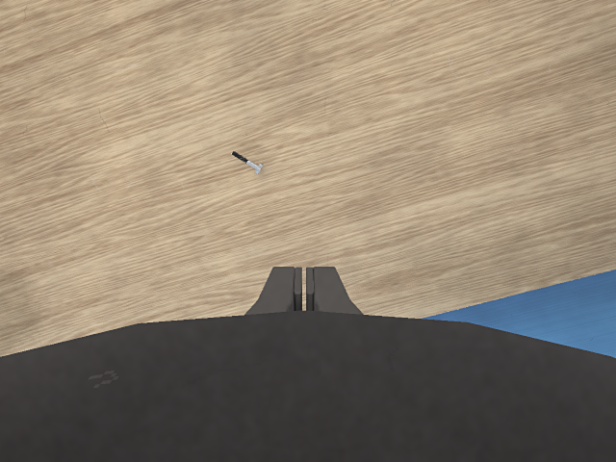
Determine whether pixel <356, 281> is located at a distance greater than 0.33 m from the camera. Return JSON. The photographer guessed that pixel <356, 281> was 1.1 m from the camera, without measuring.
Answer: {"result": true}
